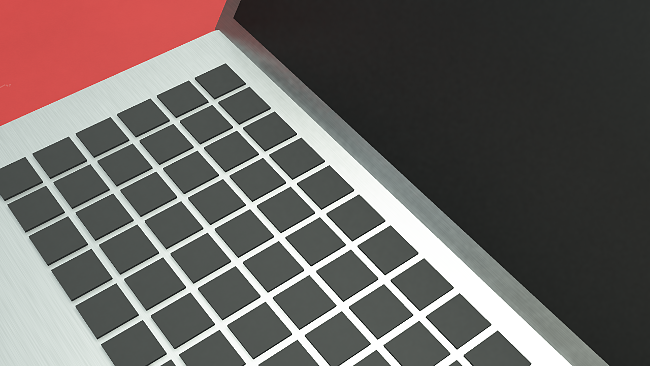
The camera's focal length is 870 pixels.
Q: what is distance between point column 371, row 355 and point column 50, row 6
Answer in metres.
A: I get 0.253 m.
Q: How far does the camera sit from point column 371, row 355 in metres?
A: Around 0.292 m.
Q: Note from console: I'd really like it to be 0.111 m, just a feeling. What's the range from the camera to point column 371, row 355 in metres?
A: I'd say 0.292 m.
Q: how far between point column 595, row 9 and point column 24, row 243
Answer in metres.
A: About 0.216 m, straight-line.
